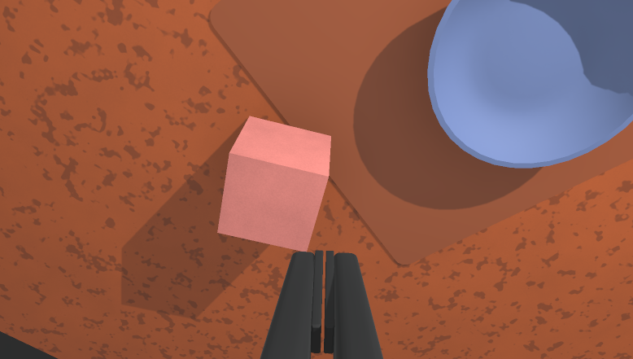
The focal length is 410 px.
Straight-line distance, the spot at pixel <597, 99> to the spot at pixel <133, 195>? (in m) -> Roughly 0.286 m
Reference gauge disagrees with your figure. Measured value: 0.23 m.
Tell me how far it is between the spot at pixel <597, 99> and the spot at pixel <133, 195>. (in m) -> 0.23 m
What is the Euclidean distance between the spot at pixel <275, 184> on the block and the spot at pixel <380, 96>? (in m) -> Roughly 0.064 m
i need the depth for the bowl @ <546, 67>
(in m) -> Roughly 0.174 m
